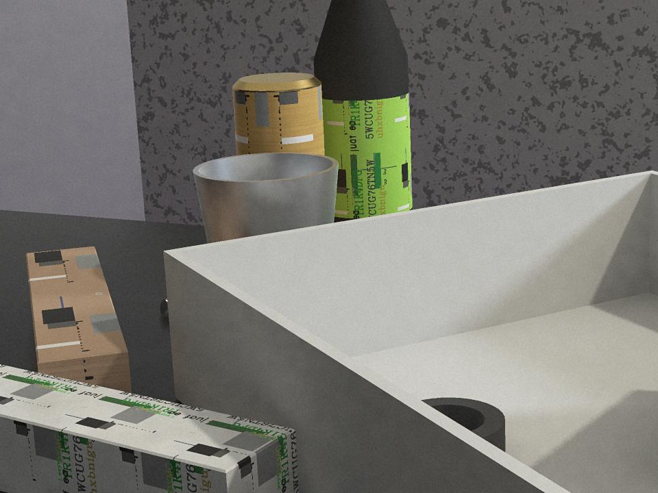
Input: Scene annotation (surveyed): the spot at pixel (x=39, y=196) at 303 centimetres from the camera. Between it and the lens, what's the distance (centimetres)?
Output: 303 cm.
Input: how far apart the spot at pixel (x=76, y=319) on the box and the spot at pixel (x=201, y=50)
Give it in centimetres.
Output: 63.7 cm.
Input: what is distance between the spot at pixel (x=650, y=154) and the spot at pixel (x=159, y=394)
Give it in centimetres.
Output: 57.1 cm.
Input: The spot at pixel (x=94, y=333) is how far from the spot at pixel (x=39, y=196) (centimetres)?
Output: 256.9 cm.
